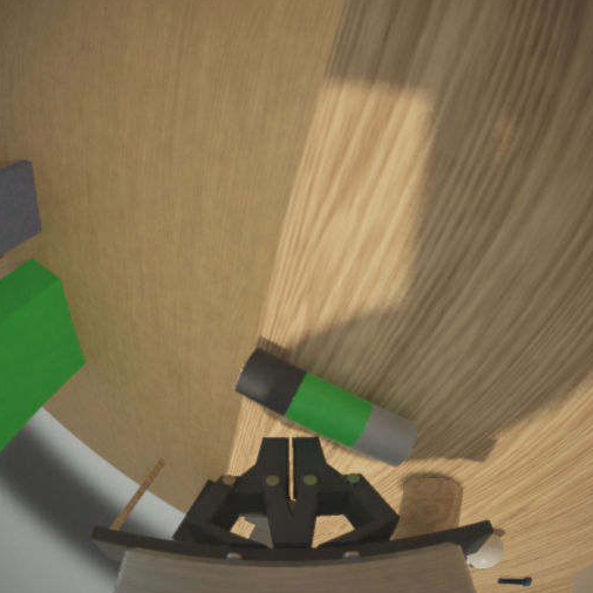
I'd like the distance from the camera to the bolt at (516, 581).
about 18.1 cm

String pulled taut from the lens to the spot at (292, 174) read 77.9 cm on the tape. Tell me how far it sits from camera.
77.9 cm

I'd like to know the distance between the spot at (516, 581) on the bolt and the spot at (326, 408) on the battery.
about 29.2 cm

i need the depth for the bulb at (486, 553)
about 13.4 cm

